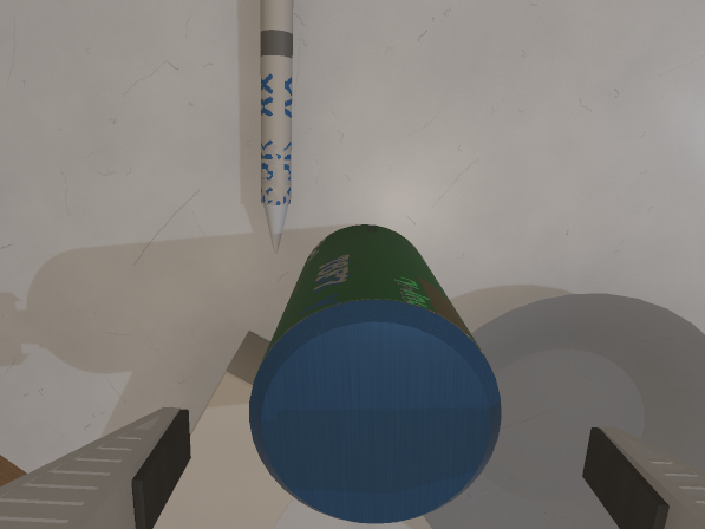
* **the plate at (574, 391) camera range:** 24.1 cm.
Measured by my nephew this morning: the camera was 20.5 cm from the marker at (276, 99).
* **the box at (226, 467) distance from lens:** 21.5 cm.
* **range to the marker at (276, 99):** 20.5 cm.
